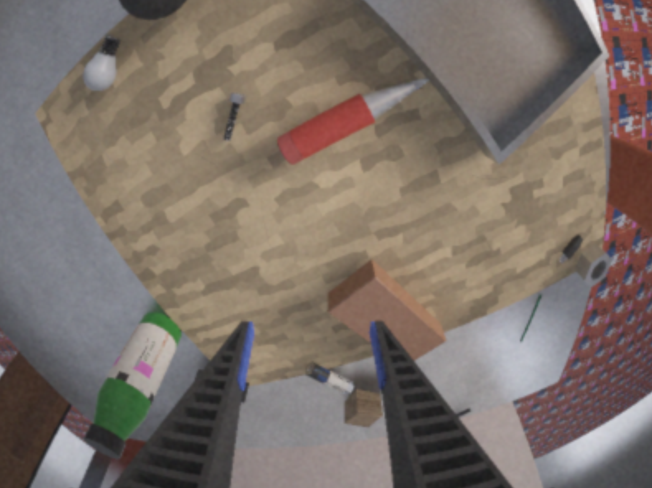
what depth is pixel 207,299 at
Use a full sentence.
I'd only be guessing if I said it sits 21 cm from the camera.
The camera is separated from pixel 207,299 by 24 cm.

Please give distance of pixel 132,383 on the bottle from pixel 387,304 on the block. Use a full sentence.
The vector from pixel 132,383 on the bottle to pixel 387,304 on the block has a length of 20 cm.

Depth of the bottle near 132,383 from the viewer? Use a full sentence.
Relative to the camera, the bottle near 132,383 sits at a depth of 18 cm.

